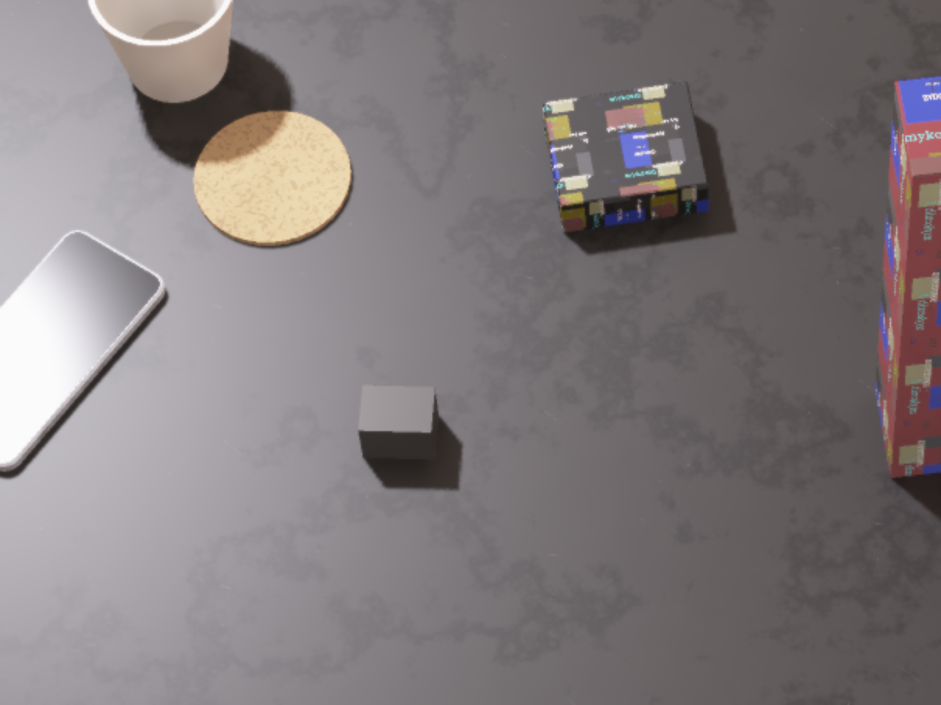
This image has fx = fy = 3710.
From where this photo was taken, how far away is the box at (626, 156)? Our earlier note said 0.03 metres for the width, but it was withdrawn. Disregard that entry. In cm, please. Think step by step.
Real size: about 8.5 cm
Edge pixels: (551, 167), (699, 145)
Size in the image = sqrt((699 - 551)^2 + (167 - 145)^2) = 150 px
Distance from the camera = focal length * real size / size in the image = 3710 * 8.5 / 150 = 210.2 cm
